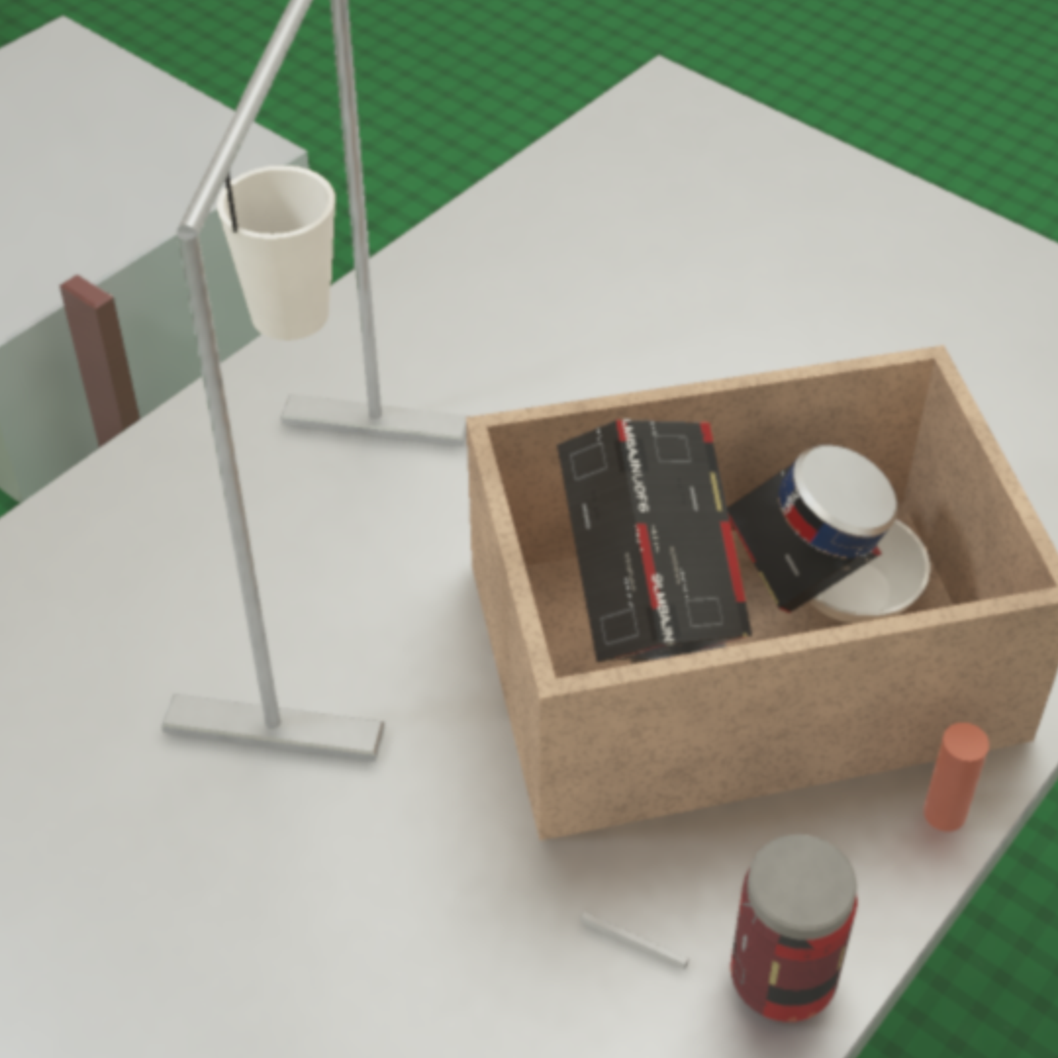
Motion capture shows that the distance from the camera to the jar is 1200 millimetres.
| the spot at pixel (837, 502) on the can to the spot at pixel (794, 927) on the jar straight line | 360 millimetres. |
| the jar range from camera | 1200 millimetres. |
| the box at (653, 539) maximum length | 177 millimetres. |
